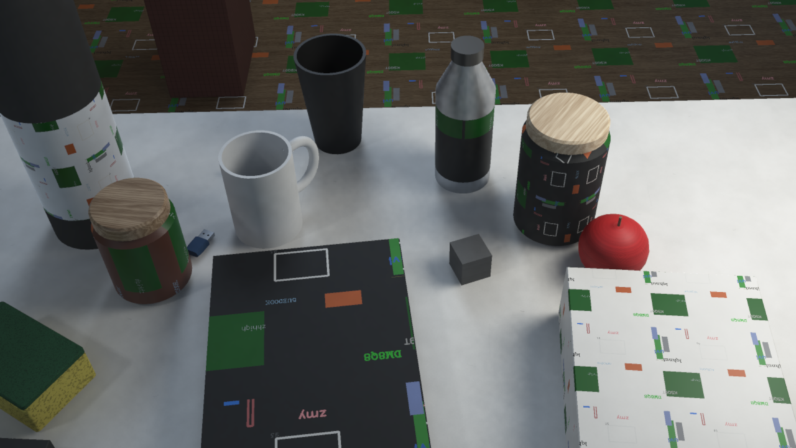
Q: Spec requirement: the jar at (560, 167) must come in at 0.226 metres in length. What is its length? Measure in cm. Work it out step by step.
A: Depth ≈ 75.9 cm
Endpoints: (544, 244), (574, 93)
Size in the image = √((574 − 544)² + (244 − 93)²) = 154 px
Focal length ≈ 830 px
True size = depth × size in the image / focal length = 75.9 × 154 / 830 = 14.1 cm
